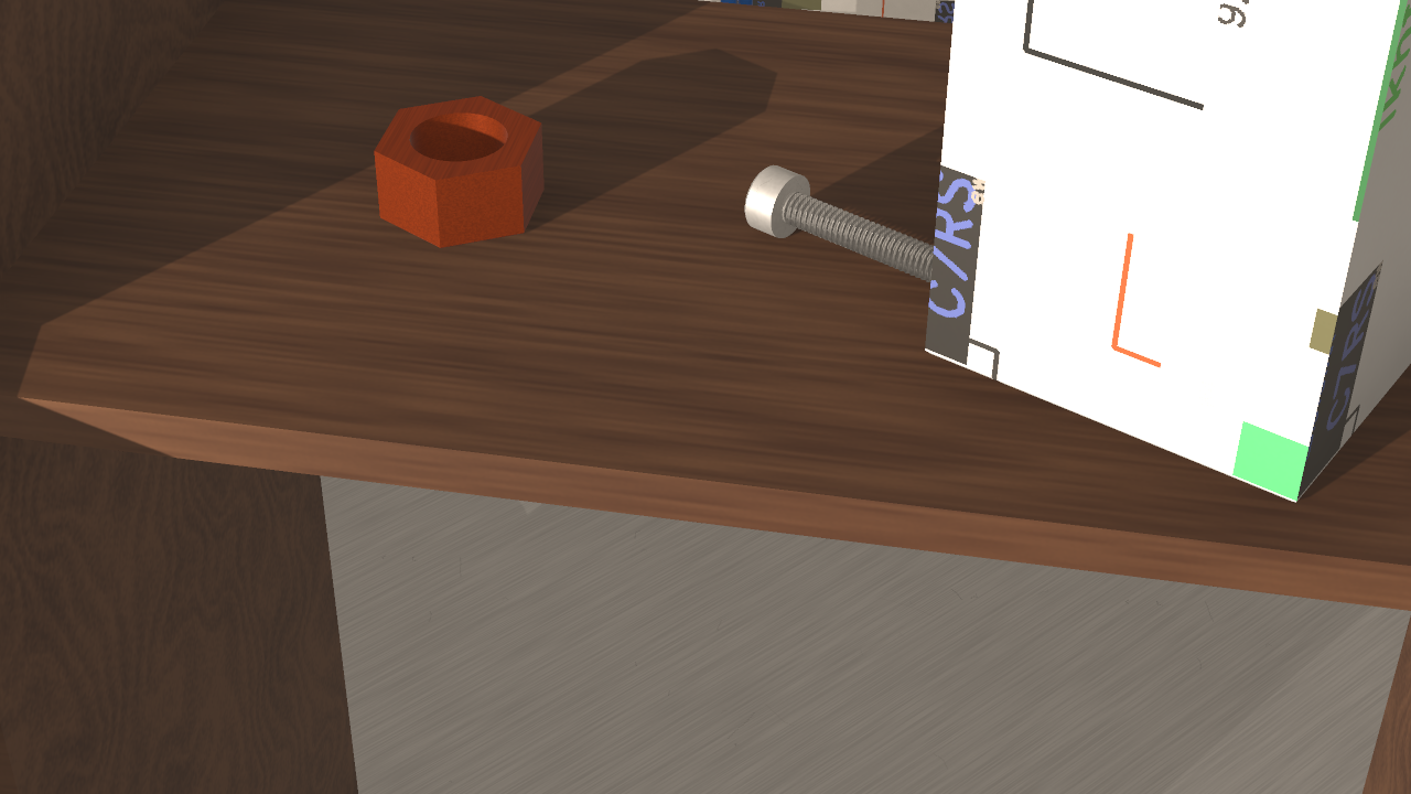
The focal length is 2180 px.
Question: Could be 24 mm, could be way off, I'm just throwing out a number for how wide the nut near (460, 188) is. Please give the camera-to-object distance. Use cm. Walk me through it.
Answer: Physical size ≈ 2.8 cm
Opposite edges: (377, 179), (542, 164)
Size in the image = √((542 - 377)² + (179 - 164)²) = 166 px
Depth = focal length · physical size / size in the image = 2180 · 2.8 / 166 = 36.8 cm
